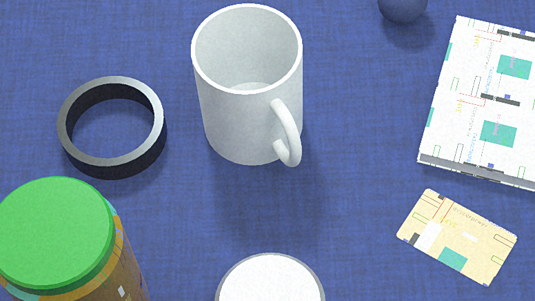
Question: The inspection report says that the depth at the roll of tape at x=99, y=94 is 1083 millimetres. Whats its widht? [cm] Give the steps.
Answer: Distance ~ 108.3 cm (as stated)
Edges: (60, 142), (163, 114)
Size in pixels = sqrt((163 - 60)**2 + (142 - 114)**2) = 107 px
Focal length ~ 920 px
Real size = distance * size in pixels / focal length = 108.3 * 107 / 920 = 12.6 cm
